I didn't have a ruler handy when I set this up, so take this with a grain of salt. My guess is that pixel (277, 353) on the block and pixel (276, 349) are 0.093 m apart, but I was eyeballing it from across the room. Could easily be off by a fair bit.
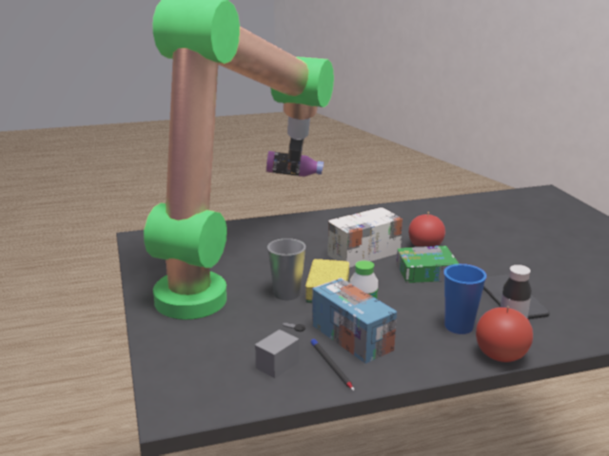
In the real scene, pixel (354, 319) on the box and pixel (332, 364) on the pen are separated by 0.075 m, point to point.
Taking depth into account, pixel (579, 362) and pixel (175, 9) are 0.831 m apart.
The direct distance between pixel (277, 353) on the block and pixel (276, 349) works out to 0.009 m.
